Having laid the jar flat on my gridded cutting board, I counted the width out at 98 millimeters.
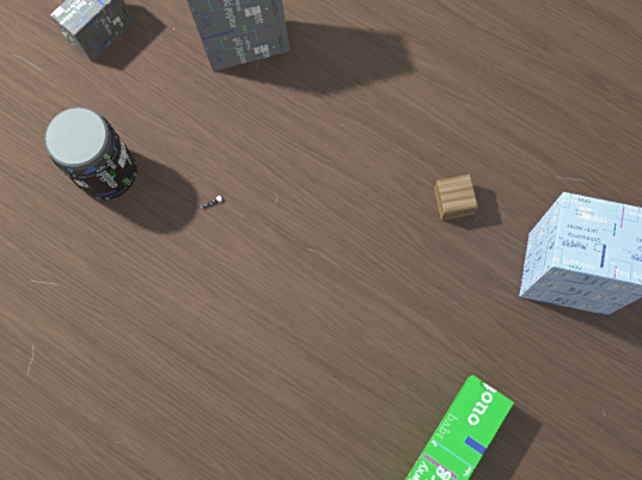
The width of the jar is 98 millimeters.
